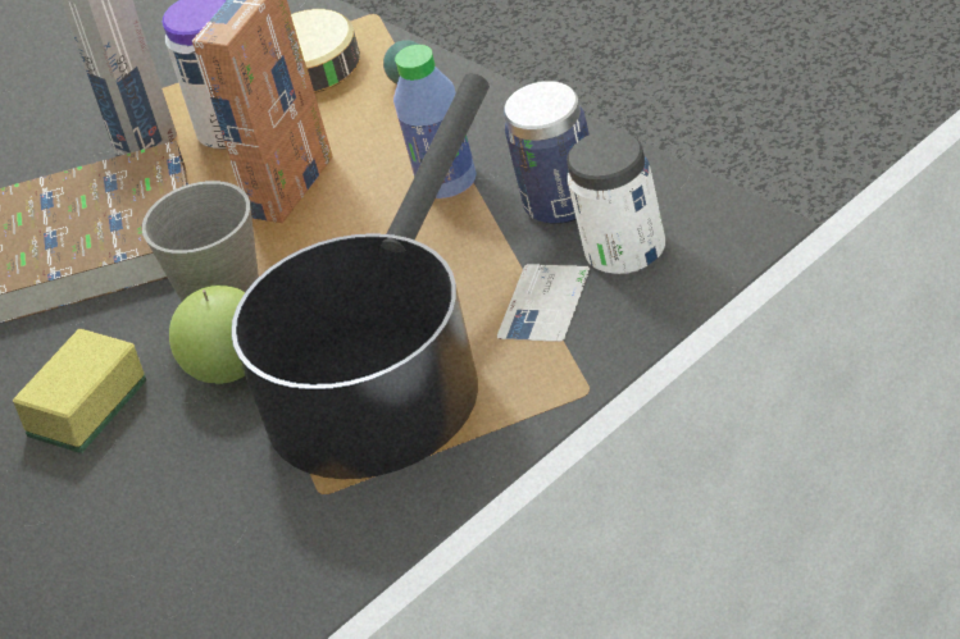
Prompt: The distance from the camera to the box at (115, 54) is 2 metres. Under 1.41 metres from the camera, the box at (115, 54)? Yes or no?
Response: no

